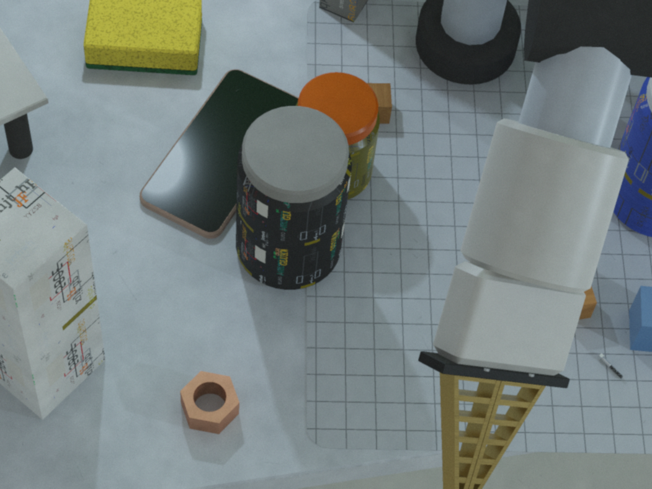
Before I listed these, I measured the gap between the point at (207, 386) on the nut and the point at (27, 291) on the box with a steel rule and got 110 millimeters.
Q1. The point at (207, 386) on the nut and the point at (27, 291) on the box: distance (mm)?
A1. 110 millimeters.

